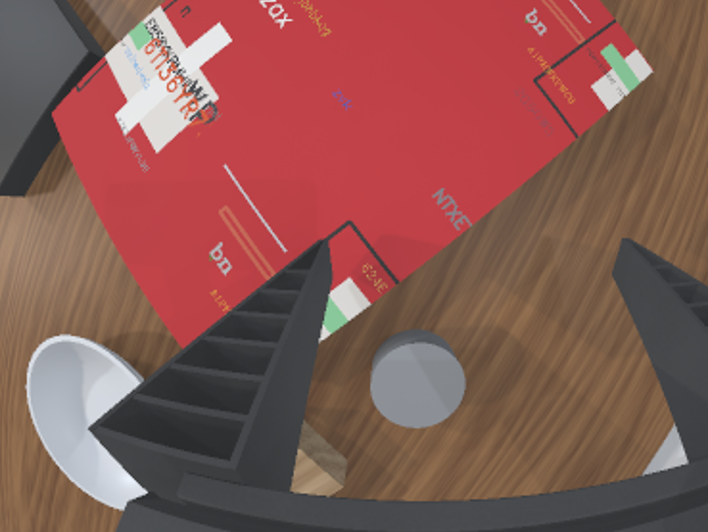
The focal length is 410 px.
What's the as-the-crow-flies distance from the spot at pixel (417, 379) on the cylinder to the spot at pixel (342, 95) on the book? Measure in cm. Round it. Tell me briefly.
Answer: approx 12 cm
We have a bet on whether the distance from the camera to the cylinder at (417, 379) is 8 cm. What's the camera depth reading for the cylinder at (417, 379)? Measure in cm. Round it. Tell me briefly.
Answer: Depth: 17 cm.
